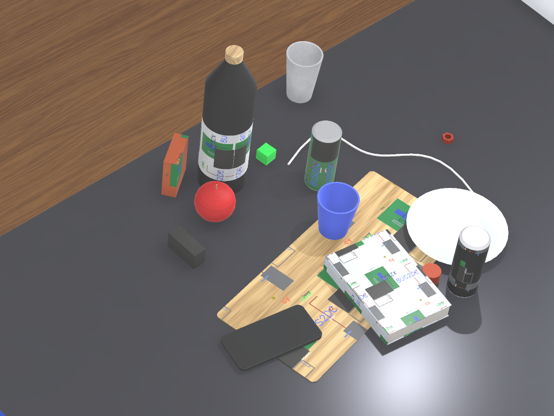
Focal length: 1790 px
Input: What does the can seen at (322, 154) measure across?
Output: 5 centimeters
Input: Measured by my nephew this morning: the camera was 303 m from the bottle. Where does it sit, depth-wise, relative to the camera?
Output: 303 m can't be right. It looks like about 303 centimeters.
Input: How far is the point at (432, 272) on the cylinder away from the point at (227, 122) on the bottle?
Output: 43 centimeters
